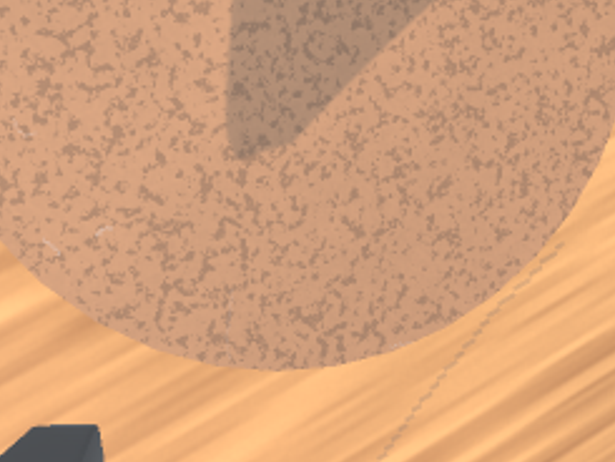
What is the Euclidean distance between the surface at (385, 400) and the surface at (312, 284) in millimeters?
23 mm
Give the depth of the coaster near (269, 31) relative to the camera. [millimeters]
137 mm
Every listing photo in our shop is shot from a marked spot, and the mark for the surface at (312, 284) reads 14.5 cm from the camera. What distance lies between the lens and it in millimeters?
145 mm
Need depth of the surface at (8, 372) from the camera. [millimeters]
140 mm
